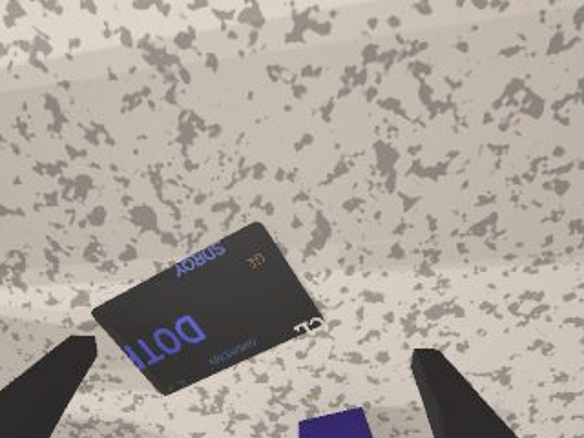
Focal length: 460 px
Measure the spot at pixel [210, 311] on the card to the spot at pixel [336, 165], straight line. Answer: 80 mm.
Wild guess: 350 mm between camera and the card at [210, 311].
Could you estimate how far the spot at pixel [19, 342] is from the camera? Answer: 198 mm.
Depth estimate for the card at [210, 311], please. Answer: 189 mm.
